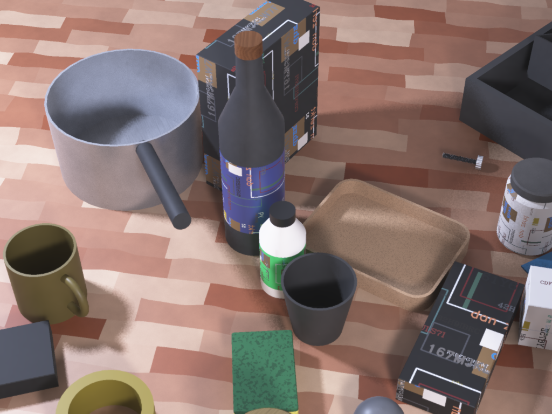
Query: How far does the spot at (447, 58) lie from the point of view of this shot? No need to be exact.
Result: roughly 152 centimeters
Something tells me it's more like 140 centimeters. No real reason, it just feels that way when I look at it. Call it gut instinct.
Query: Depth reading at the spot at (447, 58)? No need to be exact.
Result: roughly 152 centimeters
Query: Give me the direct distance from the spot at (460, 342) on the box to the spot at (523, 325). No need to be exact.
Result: roughly 8 centimeters
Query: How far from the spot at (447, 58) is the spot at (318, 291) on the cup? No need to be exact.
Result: roughly 53 centimeters
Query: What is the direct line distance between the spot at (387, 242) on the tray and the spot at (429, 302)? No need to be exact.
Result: roughly 11 centimeters
